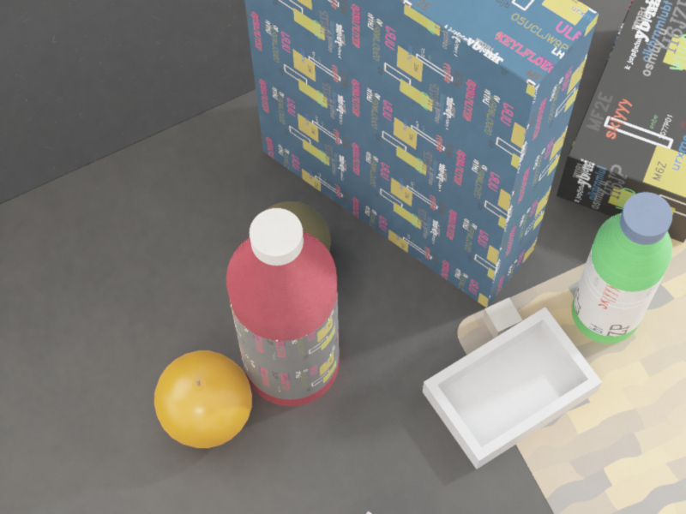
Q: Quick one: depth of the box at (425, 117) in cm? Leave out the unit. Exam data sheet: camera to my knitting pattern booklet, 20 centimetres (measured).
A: 84.7
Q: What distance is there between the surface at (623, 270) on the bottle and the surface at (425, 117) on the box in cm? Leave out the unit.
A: 16.5
